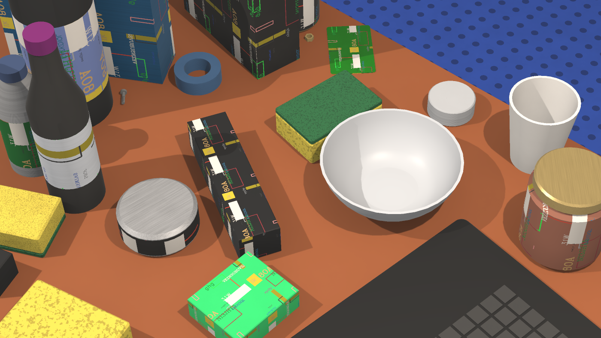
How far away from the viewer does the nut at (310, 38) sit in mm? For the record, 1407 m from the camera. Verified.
About 1407 mm, going by the photo. Is 1407 m a typo?

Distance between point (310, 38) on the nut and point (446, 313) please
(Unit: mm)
About 435 mm.

